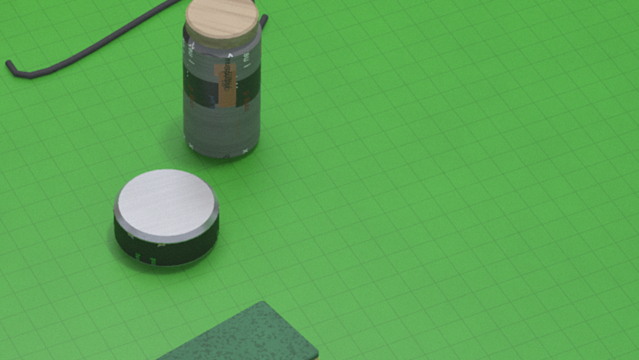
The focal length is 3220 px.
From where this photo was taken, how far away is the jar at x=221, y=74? It's 2.61 m away.
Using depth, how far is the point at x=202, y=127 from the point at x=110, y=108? Looks like 0.11 m.
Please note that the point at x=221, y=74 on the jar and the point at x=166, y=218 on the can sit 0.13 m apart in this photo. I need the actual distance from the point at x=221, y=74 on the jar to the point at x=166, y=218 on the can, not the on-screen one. 0.13 m
